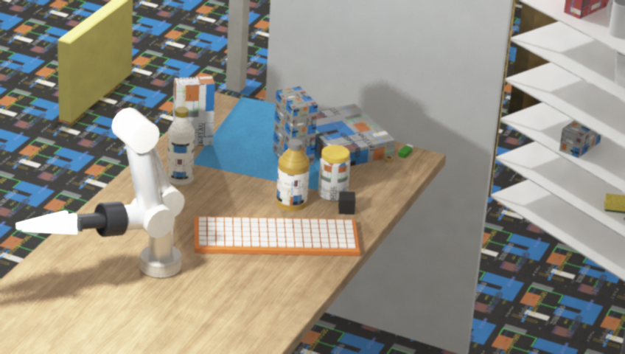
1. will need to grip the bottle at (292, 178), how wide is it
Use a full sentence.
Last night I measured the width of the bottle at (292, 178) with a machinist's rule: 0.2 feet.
The span of the bottle at (292, 178) from edge to edge is 0.2 feet.
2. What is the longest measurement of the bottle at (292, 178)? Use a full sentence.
The overall length of the bottle at (292, 178) works out to 0.5 feet.
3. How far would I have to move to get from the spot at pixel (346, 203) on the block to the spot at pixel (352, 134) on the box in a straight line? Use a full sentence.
Measured in 3D, the distance from the spot at pixel (346, 203) on the block to the spot at pixel (352, 134) on the box is 0.8 feet.
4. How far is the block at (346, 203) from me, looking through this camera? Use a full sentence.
The distance from the camera to the block at (346, 203) is 12.2 feet.
